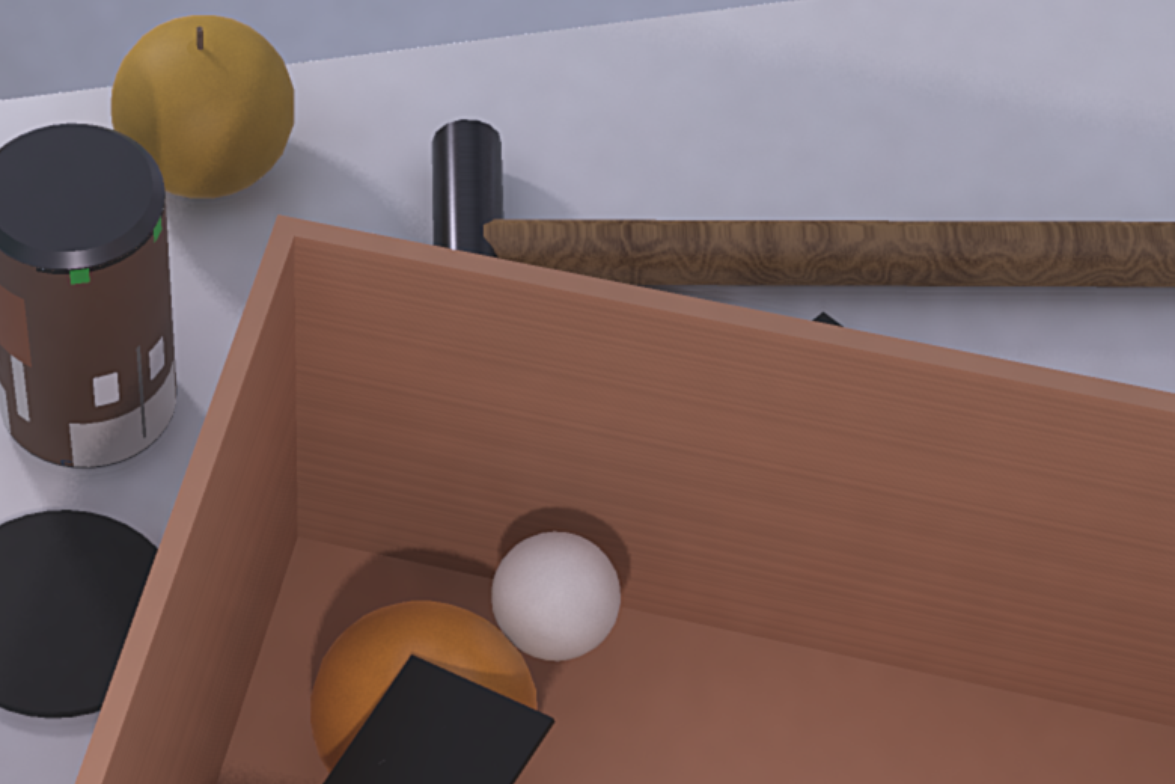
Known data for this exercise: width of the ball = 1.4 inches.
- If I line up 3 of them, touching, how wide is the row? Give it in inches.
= 4.2
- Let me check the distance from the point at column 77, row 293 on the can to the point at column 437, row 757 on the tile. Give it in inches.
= 7
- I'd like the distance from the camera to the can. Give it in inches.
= 39
